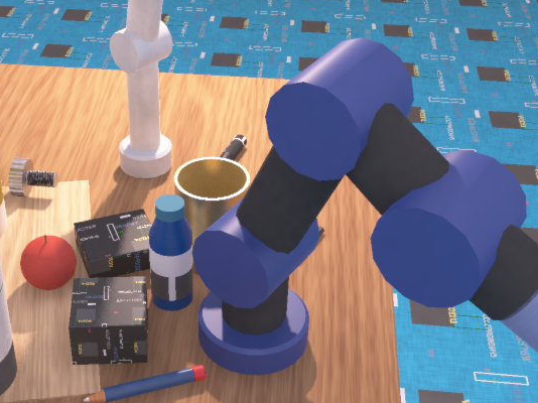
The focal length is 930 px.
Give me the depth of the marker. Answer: ~88.7 cm.
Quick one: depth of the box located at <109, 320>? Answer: ~90 cm.
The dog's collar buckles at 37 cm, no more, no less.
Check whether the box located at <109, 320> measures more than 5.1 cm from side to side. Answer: Yes.
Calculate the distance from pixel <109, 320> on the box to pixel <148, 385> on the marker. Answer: ~7.2 cm.
